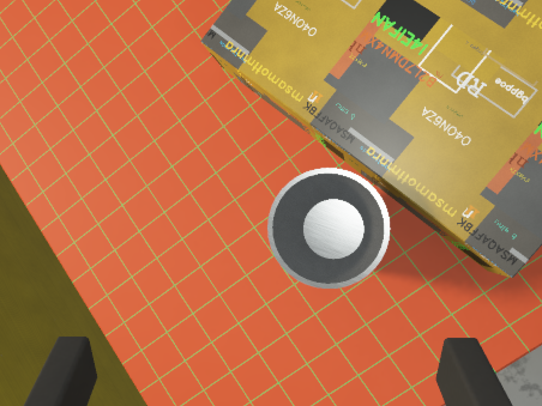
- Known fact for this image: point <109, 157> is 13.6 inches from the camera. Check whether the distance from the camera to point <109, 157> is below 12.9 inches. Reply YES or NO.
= NO
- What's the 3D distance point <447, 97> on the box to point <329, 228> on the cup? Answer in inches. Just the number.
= 4
